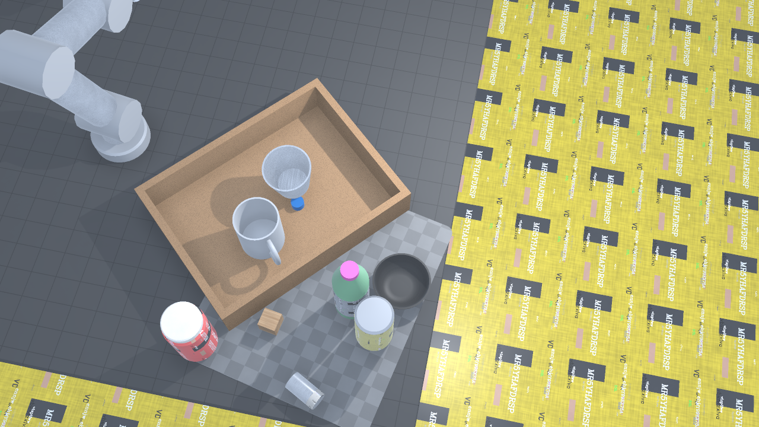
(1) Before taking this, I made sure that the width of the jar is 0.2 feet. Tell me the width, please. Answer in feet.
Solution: 0.2 feet
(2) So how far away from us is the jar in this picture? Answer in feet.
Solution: The depth is 3.7 feet.
